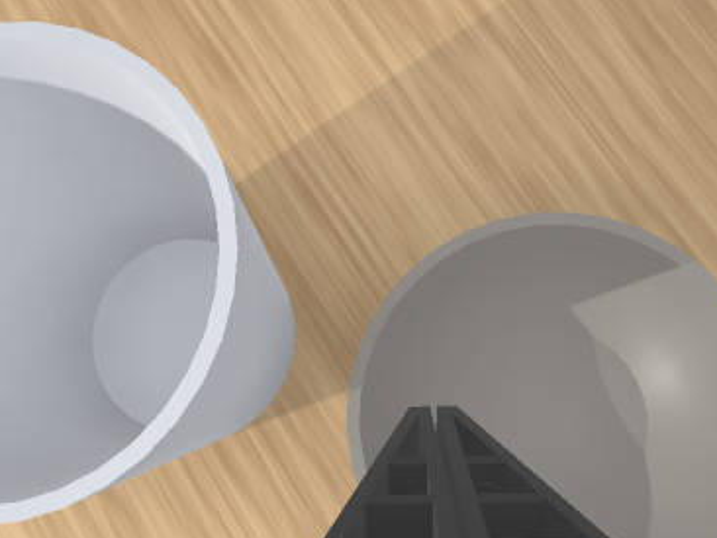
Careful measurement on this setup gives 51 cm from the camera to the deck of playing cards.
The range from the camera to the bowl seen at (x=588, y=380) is 22.1 cm.
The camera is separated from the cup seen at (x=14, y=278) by 21 cm.
